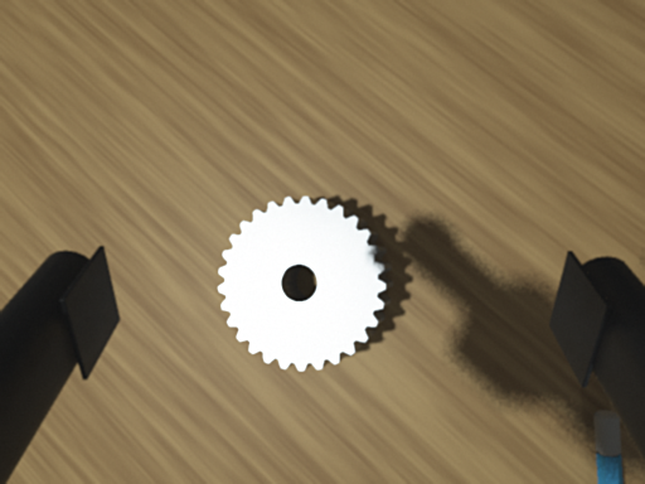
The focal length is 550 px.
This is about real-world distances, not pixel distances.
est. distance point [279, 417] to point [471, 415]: 71 millimeters
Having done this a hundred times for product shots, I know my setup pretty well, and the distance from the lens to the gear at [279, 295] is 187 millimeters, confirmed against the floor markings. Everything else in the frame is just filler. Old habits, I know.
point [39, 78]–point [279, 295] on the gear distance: 146 millimeters
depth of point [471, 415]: 190 millimeters
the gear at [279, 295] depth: 187 millimeters
